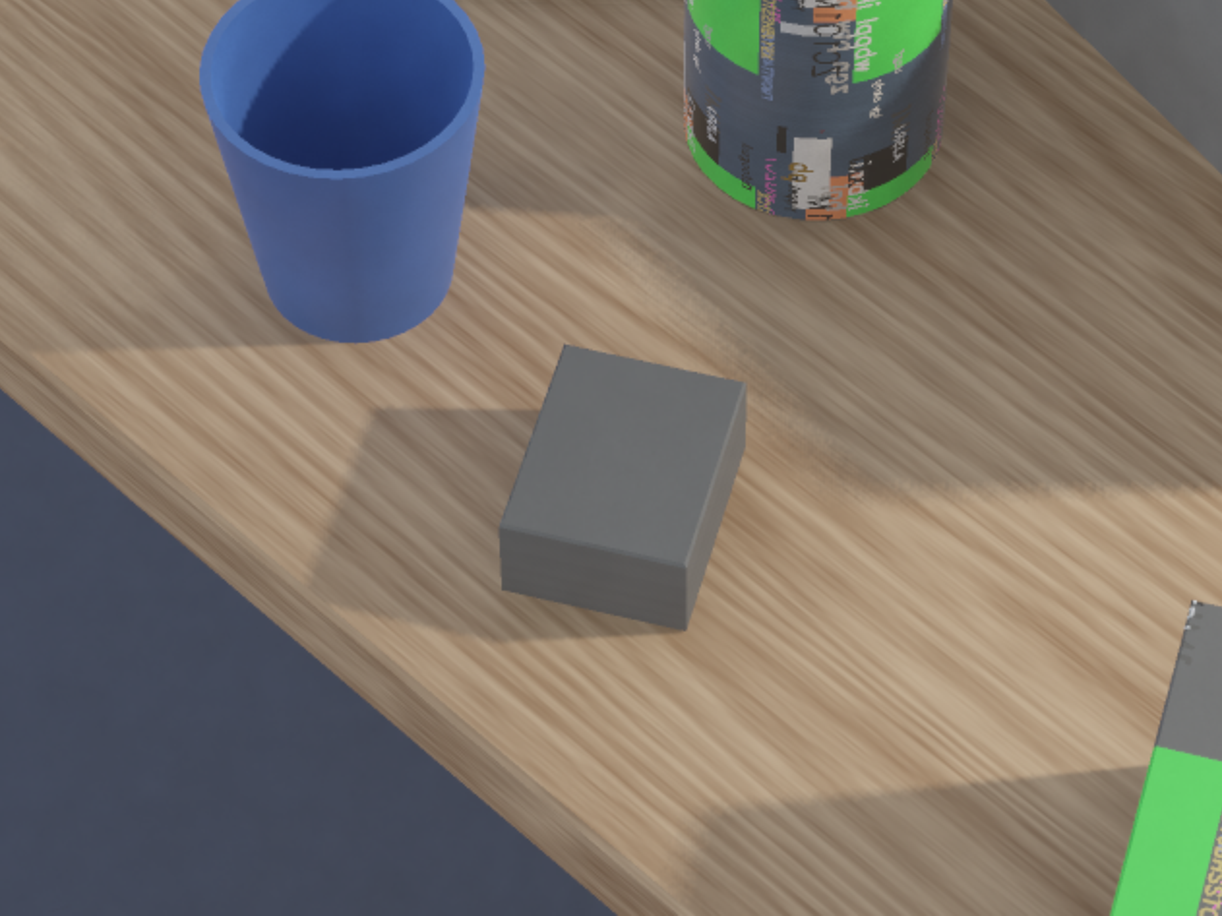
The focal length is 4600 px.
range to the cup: 1.3 meters
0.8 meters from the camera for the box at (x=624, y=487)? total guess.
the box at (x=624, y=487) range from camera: 1.2 meters
